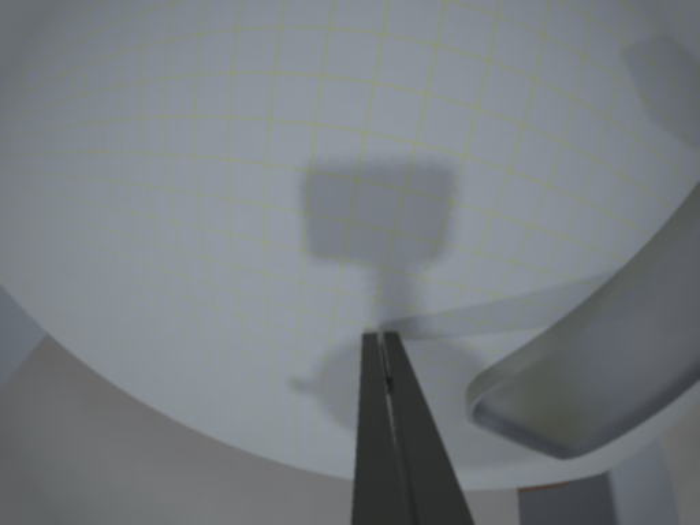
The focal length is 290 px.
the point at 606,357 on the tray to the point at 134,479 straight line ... 27.5 inches
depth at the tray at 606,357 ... 3.9 inches
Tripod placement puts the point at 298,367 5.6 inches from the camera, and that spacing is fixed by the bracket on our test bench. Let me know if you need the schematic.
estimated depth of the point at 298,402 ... 6.5 inches
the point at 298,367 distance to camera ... 5.6 inches
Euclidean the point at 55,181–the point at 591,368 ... 13.1 inches
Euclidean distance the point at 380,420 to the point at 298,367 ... 3.3 inches
